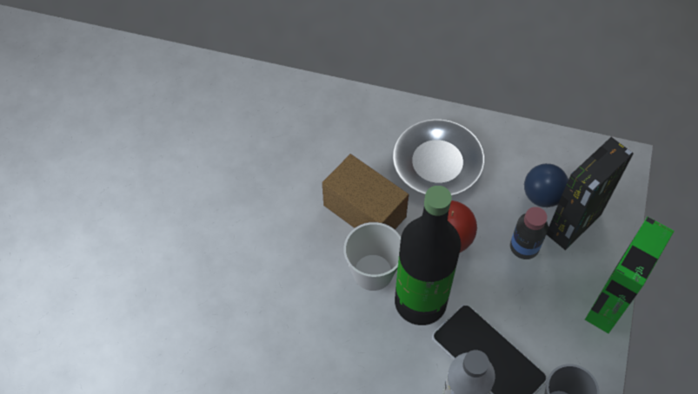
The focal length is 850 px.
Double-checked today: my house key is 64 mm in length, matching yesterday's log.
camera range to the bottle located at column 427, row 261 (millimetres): 1034
